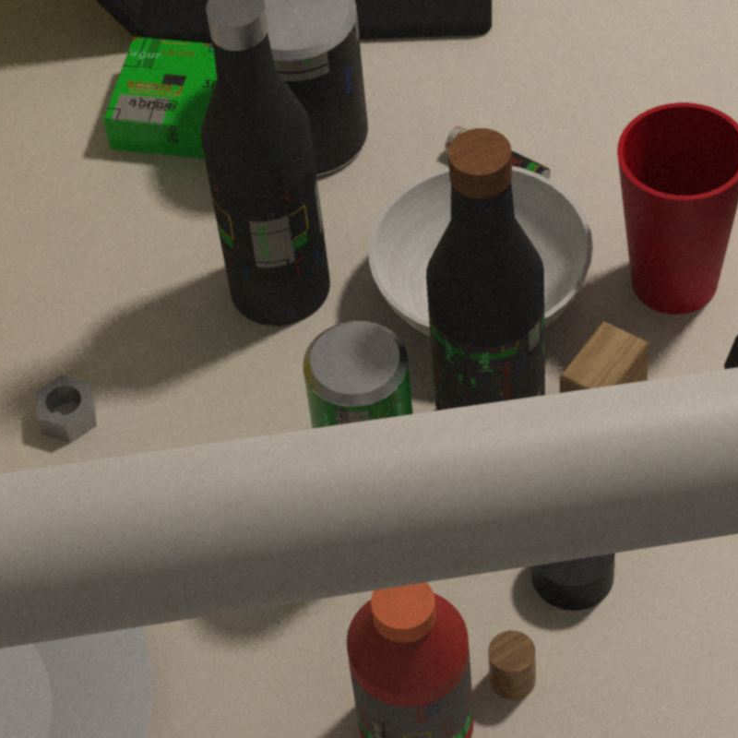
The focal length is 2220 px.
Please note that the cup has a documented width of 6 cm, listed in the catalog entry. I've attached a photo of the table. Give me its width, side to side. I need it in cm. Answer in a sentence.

Width-wise, the cup comes in at 6 cm.

